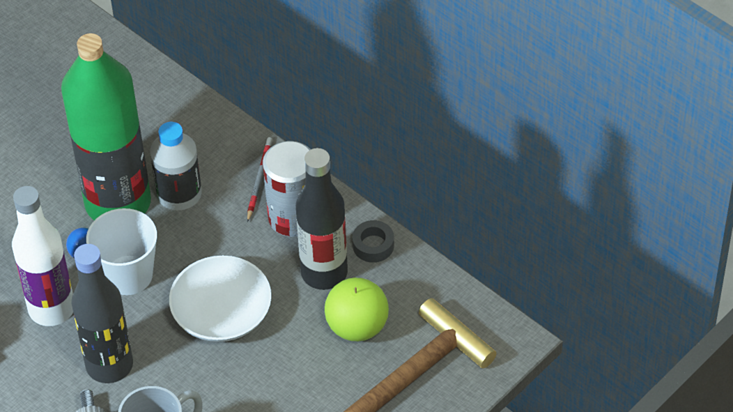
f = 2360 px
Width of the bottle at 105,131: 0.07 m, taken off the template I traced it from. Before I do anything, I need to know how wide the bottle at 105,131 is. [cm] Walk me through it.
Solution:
Actual span = 7.0 cm, as given
No estimate is needed, so the answer is 7.0 cm.
